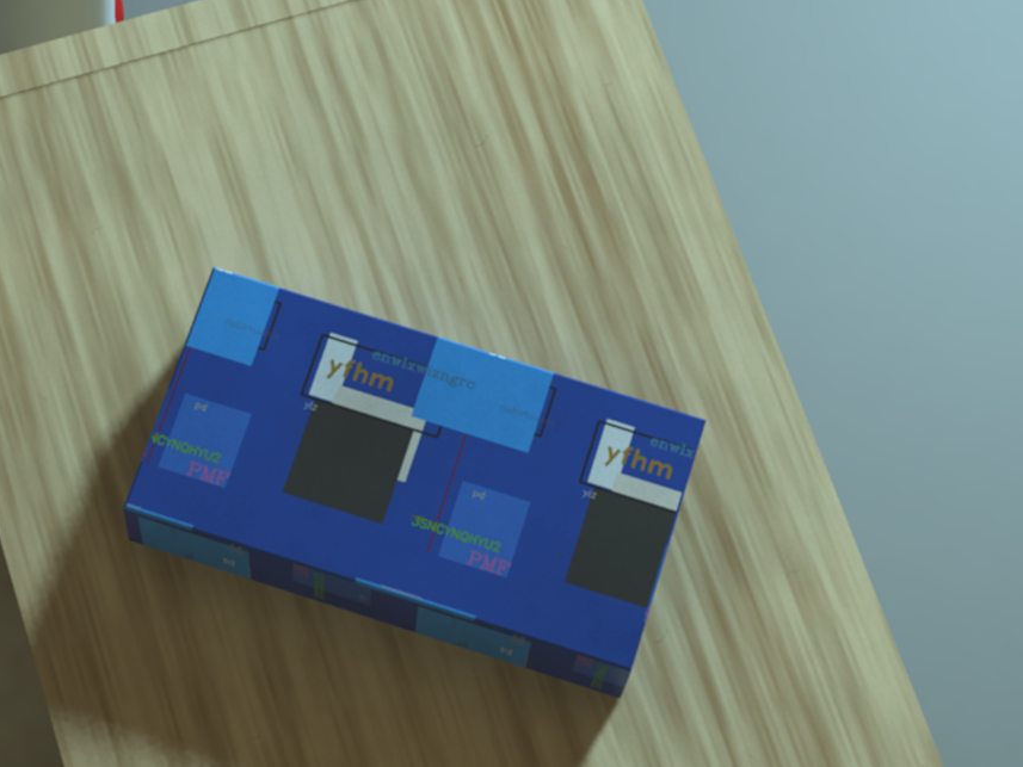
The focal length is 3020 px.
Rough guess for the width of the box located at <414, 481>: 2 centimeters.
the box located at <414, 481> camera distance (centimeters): 88
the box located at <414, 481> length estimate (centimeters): 15
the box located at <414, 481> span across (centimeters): 8
